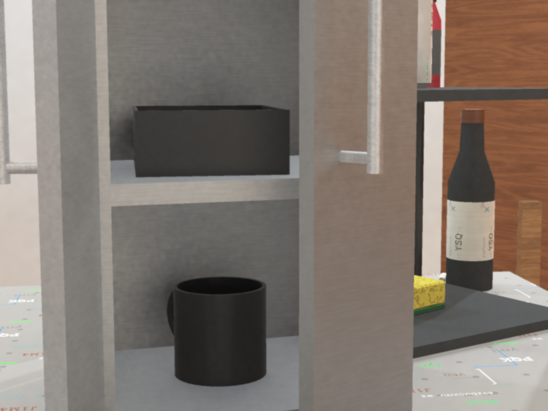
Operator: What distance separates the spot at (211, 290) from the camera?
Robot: Approximately 90.2 cm
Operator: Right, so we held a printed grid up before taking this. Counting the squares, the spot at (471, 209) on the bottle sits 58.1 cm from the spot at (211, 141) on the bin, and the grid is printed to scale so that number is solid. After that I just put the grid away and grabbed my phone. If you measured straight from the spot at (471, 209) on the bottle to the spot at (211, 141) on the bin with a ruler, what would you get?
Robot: 58.1 cm
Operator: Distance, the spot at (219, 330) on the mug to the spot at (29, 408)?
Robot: Approximately 17 cm
